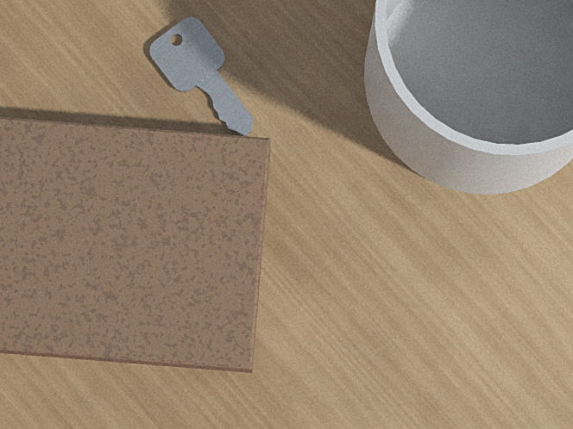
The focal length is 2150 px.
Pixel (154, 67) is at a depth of 26.9 inches.
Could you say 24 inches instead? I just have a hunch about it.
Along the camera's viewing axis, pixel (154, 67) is 26.9 inches out.
